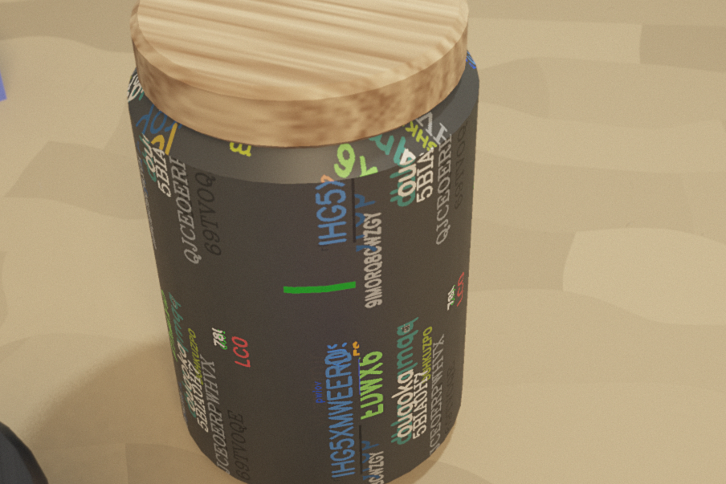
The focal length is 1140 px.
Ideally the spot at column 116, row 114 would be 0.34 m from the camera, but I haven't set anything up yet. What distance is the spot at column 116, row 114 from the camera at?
0.453 m
